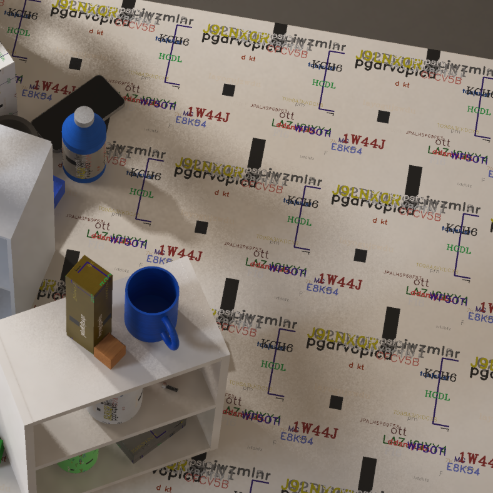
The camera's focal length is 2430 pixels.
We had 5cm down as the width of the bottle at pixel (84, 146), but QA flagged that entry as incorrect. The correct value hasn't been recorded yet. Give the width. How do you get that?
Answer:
Distance ≈ 366.4 cm
Edges: (62, 144), (106, 144)
Span in the image = 106 - 62 = 44 px
Actual span = distance * span in the image / focal length = 366.4 * 44 / 2430 = 6.6 cm
